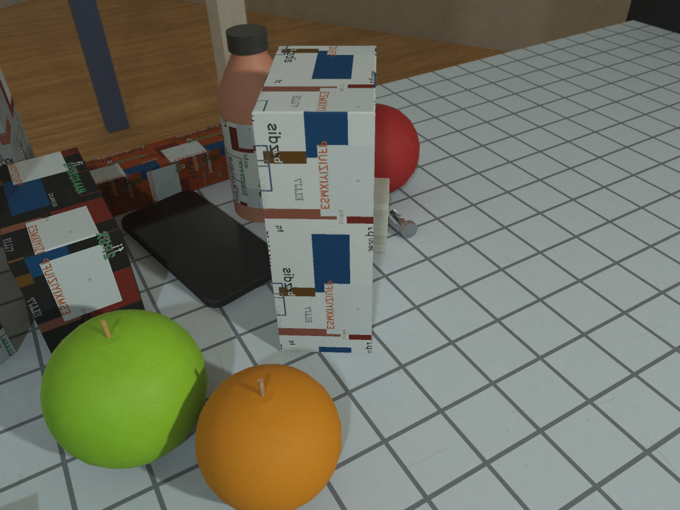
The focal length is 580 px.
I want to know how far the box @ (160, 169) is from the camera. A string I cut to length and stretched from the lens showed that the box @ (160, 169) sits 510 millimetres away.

510 millimetres.

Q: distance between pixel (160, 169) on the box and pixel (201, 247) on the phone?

98 millimetres.

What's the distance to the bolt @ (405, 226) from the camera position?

467 millimetres.

